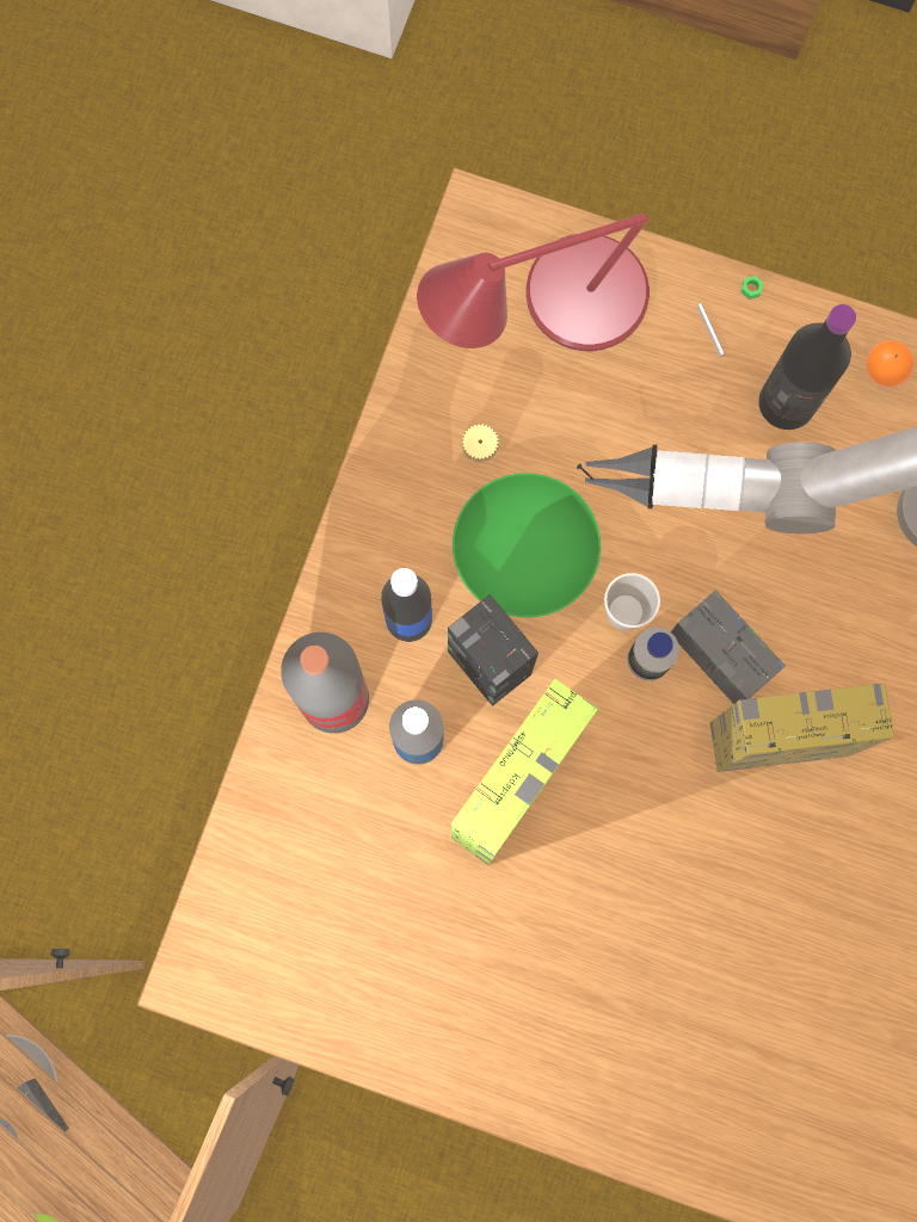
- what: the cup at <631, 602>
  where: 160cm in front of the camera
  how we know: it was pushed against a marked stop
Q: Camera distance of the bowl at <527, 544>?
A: Approximately 161cm
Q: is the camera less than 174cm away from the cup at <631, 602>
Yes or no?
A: Yes
